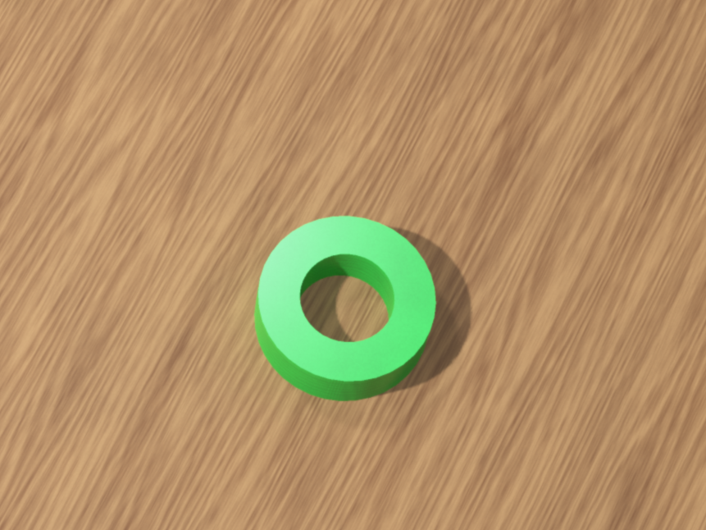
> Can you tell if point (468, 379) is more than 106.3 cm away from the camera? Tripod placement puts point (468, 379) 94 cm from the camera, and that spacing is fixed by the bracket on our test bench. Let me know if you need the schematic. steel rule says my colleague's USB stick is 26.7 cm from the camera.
no
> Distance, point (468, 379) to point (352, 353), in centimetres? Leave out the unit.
3.7
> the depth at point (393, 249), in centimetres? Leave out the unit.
93.6
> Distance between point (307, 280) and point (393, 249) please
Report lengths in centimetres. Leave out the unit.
2.6
